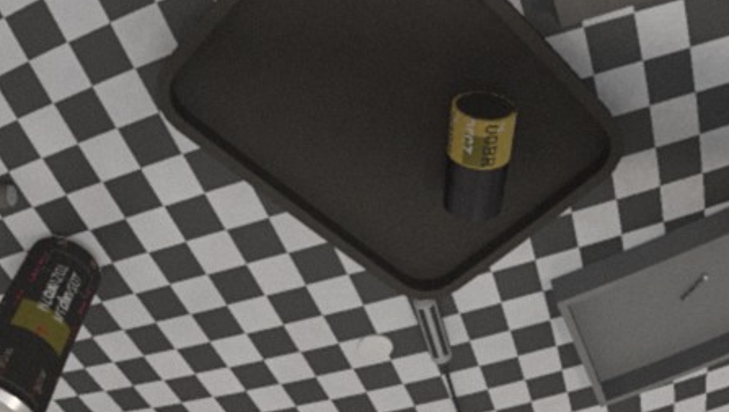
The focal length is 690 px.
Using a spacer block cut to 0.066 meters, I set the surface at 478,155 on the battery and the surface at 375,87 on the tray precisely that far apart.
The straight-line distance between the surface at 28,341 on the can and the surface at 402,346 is 0.254 meters.
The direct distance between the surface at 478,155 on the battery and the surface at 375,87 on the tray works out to 0.066 meters.
